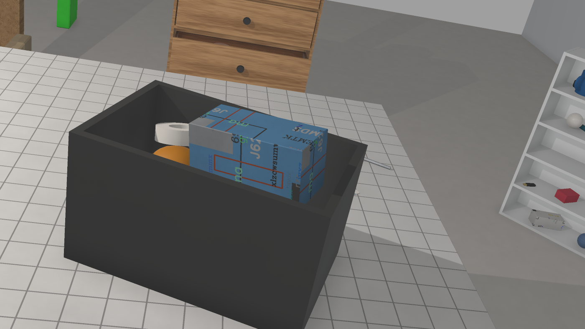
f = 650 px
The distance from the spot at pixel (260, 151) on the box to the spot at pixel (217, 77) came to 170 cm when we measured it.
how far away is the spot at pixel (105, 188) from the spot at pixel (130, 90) 57.1 cm
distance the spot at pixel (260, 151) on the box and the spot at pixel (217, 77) 170 cm
